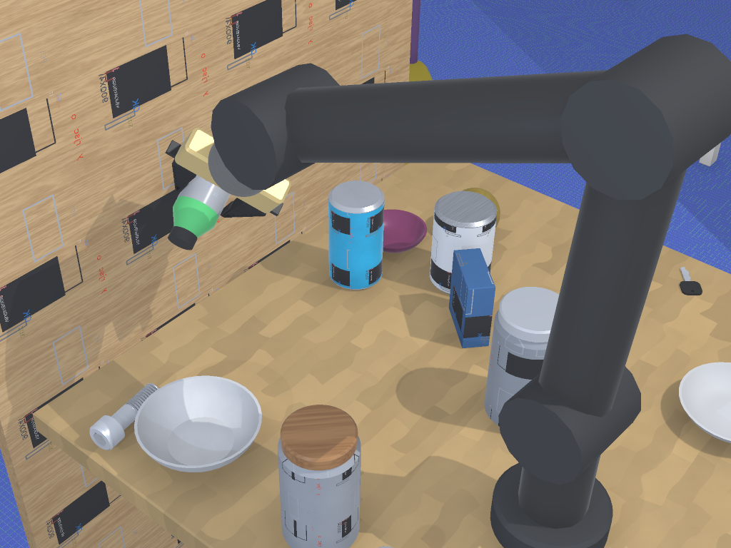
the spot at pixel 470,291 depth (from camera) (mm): 1149
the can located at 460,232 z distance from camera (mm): 1212
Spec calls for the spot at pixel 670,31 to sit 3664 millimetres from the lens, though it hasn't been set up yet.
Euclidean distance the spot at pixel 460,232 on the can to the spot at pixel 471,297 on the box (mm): 94
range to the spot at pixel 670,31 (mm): 3348
